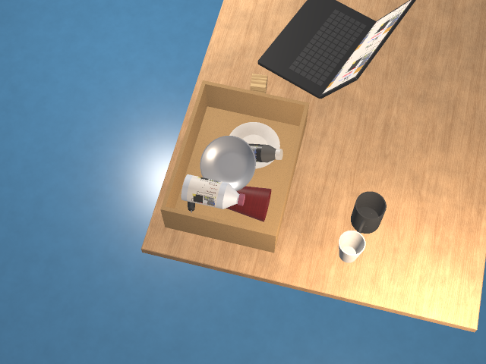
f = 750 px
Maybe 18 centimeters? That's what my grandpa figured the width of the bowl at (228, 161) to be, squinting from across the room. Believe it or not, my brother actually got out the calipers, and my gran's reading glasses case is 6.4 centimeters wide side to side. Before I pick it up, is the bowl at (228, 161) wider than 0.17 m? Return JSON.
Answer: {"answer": false}
